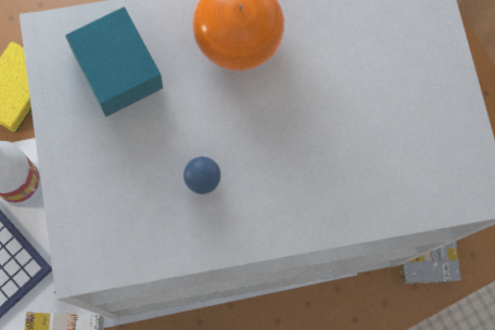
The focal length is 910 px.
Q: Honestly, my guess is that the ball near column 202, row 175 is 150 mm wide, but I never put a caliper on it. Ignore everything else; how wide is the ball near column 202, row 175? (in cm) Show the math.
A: Depth: about 73.4 cm
Endpoints: (189, 188), (215, 162)
Size in pixels = sqrt((215 - 189)^2 + (188 - 162)^2) = 37 px
Physical size = depth * size in pixels / focal length = 73.4 * 37 / 910 = 3.0 cm
